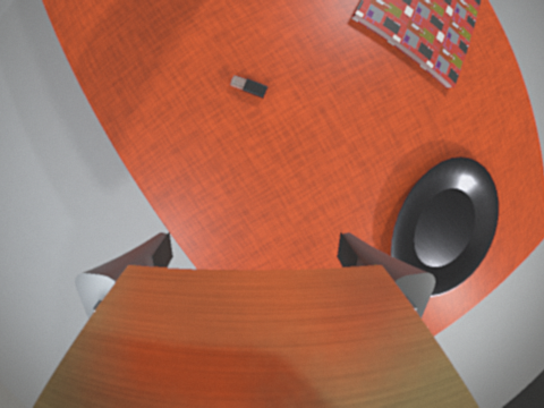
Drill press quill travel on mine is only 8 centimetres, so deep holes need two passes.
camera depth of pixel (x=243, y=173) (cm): 31
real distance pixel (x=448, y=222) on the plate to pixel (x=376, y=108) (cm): 20
